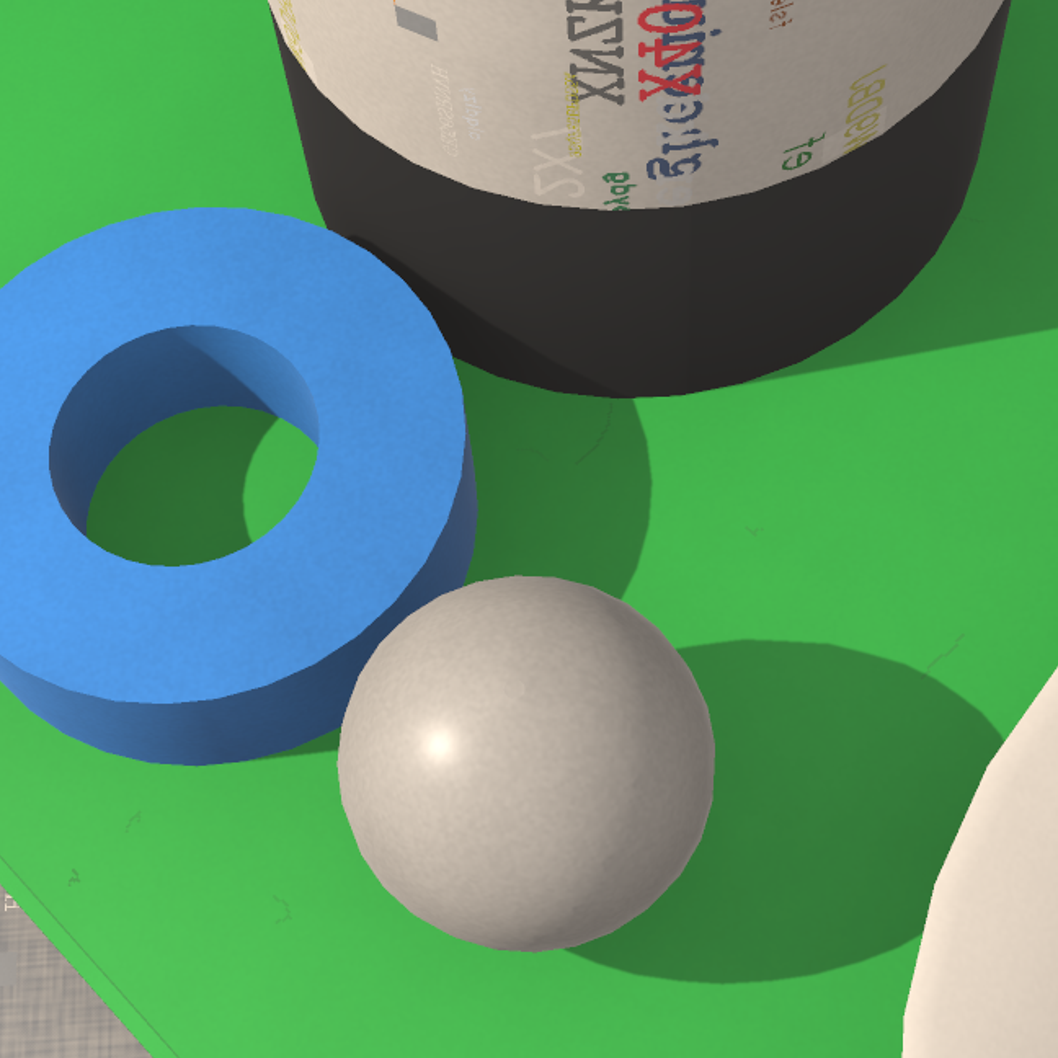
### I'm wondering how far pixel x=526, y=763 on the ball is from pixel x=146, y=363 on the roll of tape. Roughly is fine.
It's about 8 centimeters.

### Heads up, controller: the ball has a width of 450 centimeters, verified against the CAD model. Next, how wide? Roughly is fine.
It looks closer to 4 centimeters, so I'd double-check that 450 centimeters.

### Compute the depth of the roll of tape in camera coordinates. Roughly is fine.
Estimated at 27 centimeters.

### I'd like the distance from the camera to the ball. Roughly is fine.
I'd say 22 centimeters.

